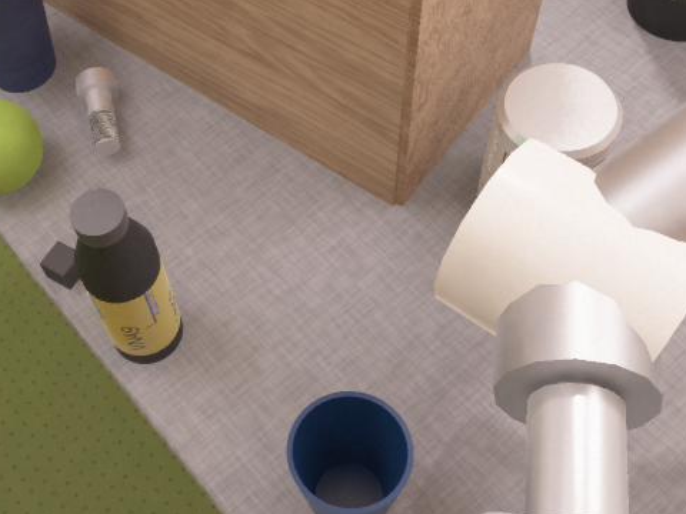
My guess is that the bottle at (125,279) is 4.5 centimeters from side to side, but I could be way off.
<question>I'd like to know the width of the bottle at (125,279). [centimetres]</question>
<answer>4.6 centimeters</answer>
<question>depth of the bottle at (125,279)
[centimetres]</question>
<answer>54.2 centimeters</answer>
